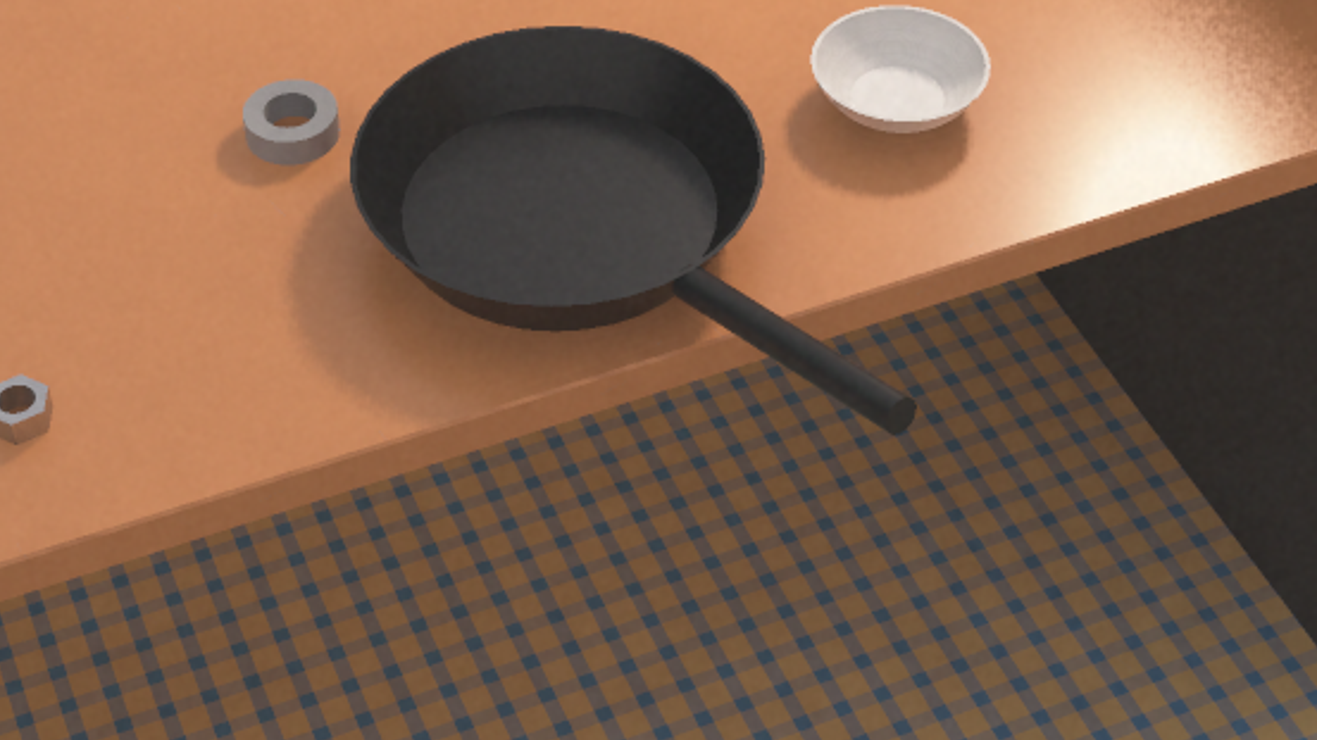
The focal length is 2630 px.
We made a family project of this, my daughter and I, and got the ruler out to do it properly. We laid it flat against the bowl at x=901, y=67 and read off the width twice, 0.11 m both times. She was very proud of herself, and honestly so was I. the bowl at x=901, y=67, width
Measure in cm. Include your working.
Physical size ≈ 11.0 cm (given)
Answer: 11.0 cm
